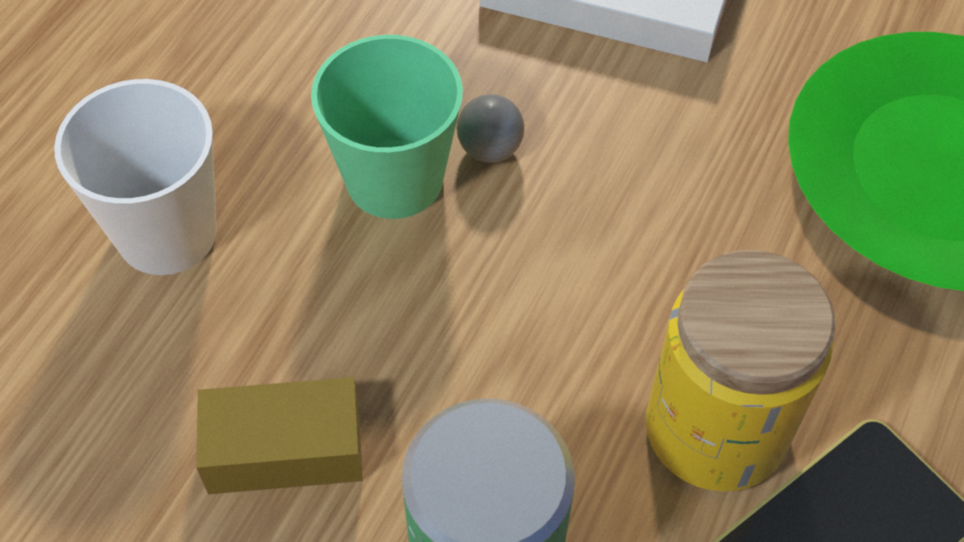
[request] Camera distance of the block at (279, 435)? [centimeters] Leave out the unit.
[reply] 65.6
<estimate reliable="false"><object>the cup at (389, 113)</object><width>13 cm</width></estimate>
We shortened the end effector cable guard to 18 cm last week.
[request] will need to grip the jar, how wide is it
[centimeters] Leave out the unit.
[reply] 7.2
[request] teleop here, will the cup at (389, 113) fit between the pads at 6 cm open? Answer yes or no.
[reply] no
